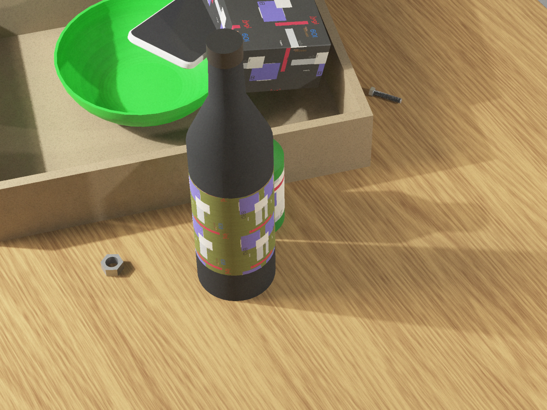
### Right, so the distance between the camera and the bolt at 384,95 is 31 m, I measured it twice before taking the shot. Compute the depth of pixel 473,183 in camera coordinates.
Pixel 473,183 sits about 1.43 m away.

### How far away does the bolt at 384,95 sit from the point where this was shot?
Roughly 1.5 m. The 31 m figure must have the wrong number or unit.

